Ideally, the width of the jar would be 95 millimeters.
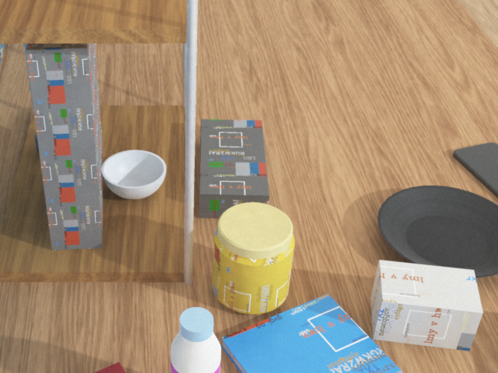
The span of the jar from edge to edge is 84 millimeters.
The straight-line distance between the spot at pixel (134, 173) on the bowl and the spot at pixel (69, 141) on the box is 215 millimeters.
